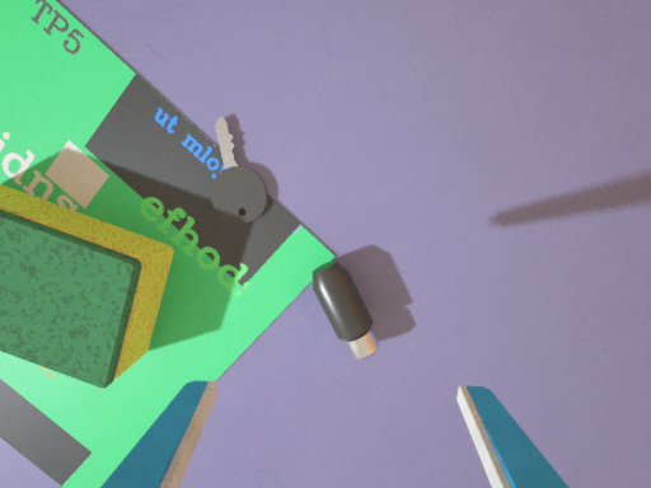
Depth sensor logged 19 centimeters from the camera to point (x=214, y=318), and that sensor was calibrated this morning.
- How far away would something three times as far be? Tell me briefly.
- It works out to 57 centimeters.
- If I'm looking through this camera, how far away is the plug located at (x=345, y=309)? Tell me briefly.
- 16.3 centimeters from the camera.
